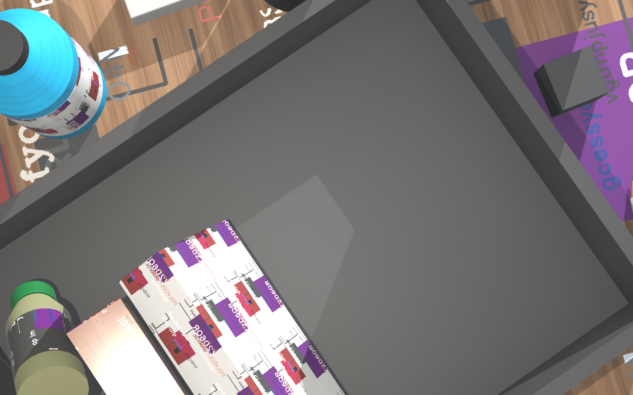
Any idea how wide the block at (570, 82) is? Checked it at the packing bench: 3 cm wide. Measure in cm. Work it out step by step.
True size: about 3.0 cm (as stated)
Answer: 3.0 cm
